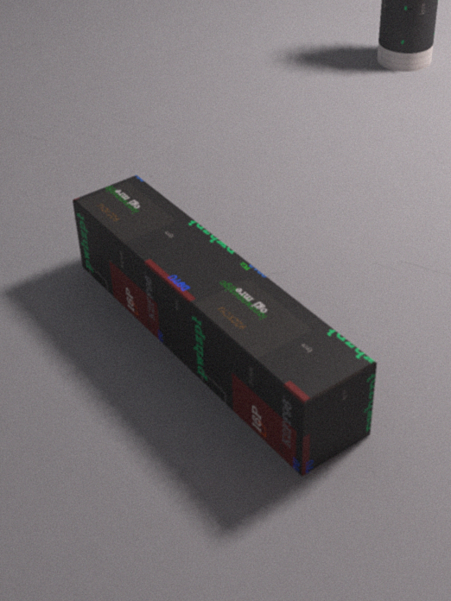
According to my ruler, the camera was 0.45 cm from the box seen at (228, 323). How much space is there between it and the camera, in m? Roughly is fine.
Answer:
About 0.45 m, going by the photo. Is 0.45 cm a typo?
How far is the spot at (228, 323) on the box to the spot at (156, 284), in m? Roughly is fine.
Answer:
About 0.05 m, straight-line.
